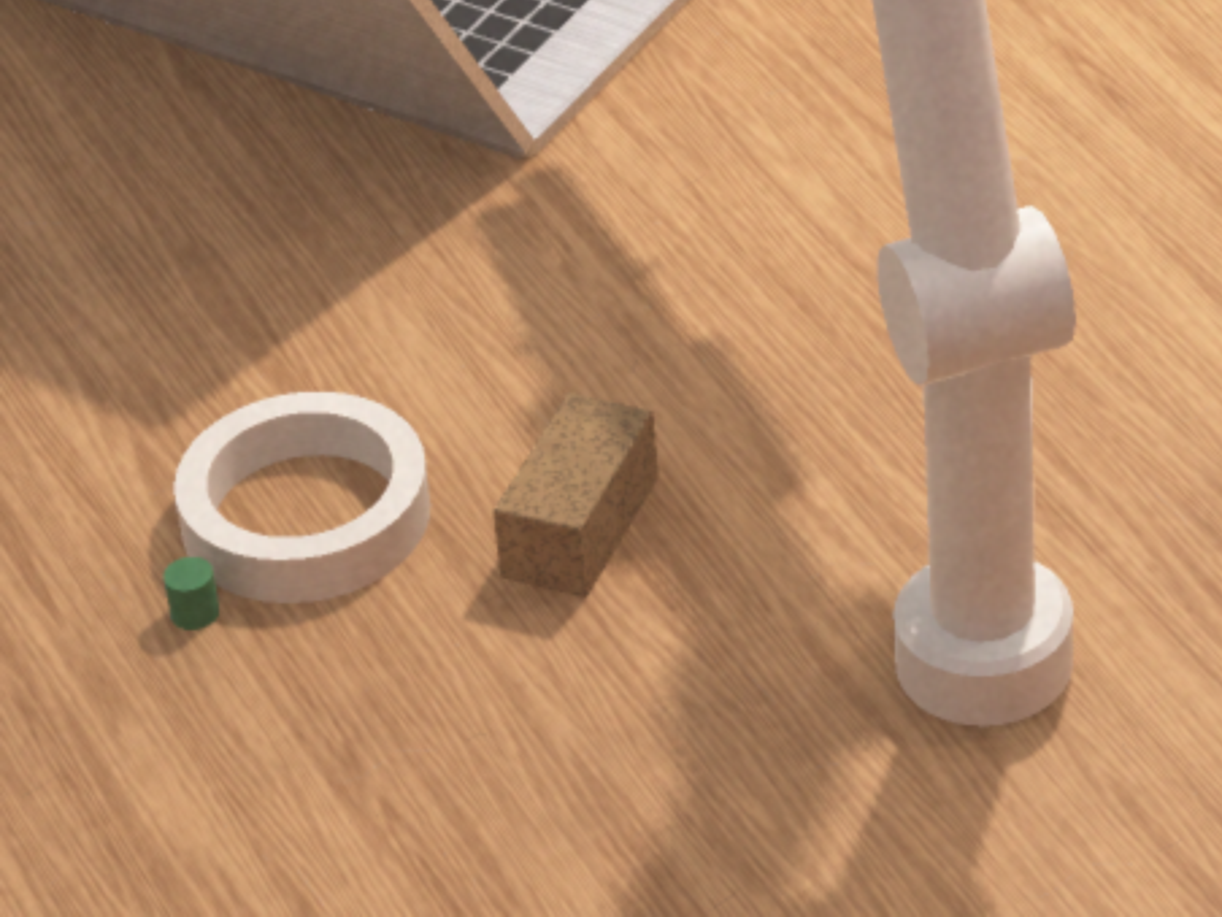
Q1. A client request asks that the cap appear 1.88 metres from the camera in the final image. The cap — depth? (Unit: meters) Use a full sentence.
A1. The cap has a depth from the camera of 1.72 metres.

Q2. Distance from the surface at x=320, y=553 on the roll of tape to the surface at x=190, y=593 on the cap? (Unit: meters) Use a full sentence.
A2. Measured in 3D, the distance from the surface at x=190, y=593 on the cap to the surface at x=320, y=553 on the roll of tape is 0.05 metres.

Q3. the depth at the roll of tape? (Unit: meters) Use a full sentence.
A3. Measured from the camera, the roll of tape is 1.74 metres away.

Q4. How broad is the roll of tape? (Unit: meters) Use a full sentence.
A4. The true width of the roll of tape is 0.1 metres.

